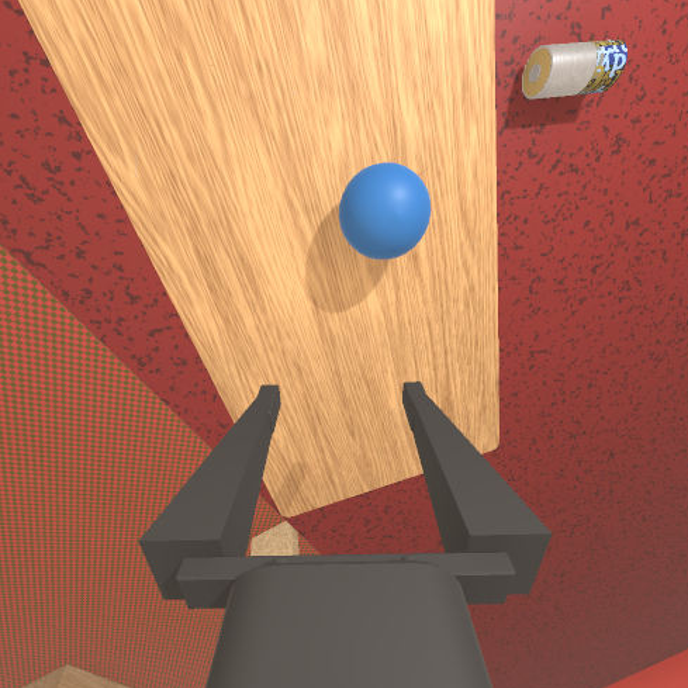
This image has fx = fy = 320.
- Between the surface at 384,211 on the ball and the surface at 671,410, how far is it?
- Approximately 455 millimetres
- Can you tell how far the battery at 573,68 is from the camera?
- Approximately 189 millimetres
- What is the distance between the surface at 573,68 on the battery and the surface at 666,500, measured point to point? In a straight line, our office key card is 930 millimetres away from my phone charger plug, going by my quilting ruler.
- Approximately 596 millimetres
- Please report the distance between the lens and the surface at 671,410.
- Approximately 398 millimetres
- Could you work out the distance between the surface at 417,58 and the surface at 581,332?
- Approximately 274 millimetres
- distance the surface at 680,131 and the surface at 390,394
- Approximately 301 millimetres
